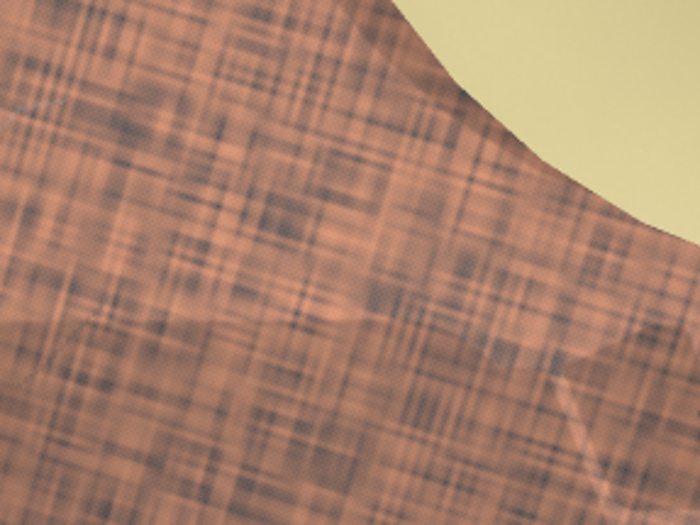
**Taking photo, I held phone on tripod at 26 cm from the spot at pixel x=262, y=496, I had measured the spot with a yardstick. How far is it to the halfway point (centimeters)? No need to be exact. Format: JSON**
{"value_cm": 13}

